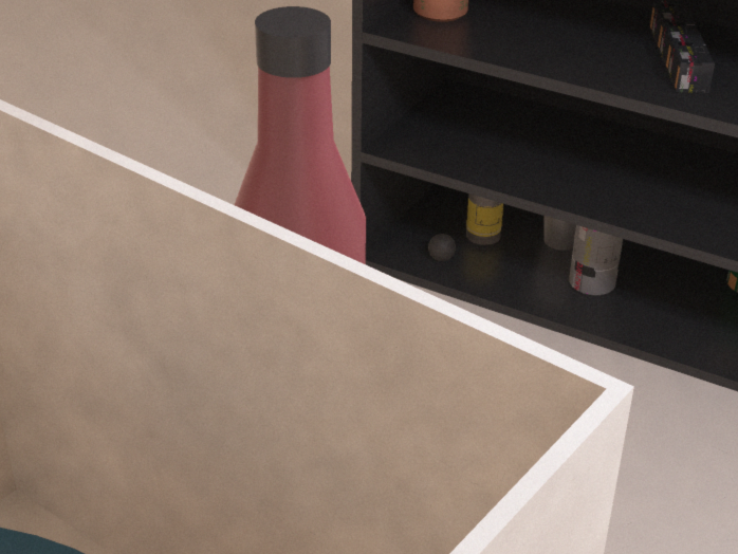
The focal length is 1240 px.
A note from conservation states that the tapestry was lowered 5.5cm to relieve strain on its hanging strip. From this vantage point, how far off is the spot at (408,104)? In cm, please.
about 179.9cm
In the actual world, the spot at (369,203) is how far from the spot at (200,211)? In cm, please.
about 138.2cm
